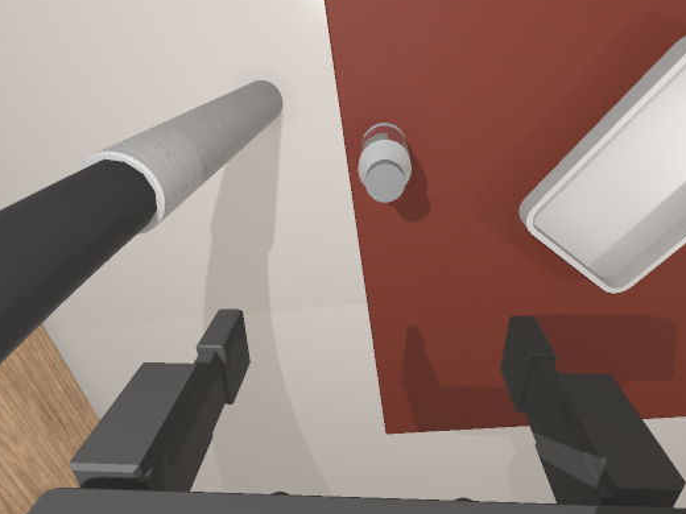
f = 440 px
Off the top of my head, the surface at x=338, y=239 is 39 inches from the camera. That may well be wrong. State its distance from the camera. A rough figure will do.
46 inches
